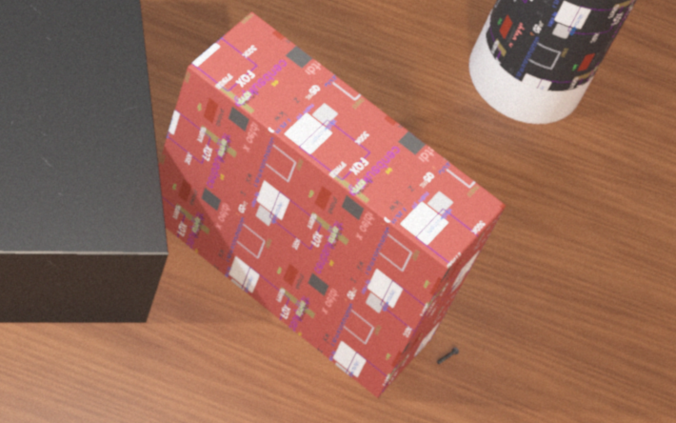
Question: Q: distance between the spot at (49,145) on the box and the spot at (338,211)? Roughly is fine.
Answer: approx. 0.2 m

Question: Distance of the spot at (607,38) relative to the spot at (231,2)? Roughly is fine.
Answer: approx. 0.3 m

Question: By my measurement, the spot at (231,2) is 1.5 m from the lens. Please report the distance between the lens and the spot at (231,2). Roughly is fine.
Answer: 1.5 m

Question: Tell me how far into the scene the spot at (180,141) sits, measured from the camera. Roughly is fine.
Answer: approx. 1.3 m

